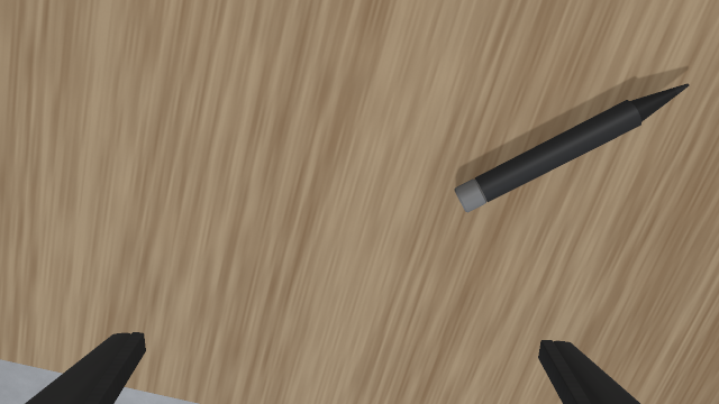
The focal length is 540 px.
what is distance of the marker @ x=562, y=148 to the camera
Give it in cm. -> About 26.8 cm from the camera.
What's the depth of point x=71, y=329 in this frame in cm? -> Maybe 31.8 cm.
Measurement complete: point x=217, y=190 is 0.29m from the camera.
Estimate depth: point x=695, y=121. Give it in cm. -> It's 27.8 cm away.
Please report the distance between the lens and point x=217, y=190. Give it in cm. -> You said it's 29 cm.
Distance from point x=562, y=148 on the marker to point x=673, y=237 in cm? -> 9.1 cm
